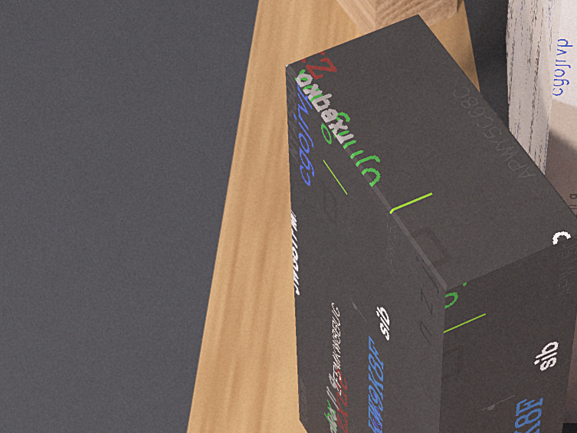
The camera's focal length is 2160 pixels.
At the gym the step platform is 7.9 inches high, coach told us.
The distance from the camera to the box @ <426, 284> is 19.8 inches.
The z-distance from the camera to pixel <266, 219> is 28 inches.
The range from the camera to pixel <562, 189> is 22.5 inches.
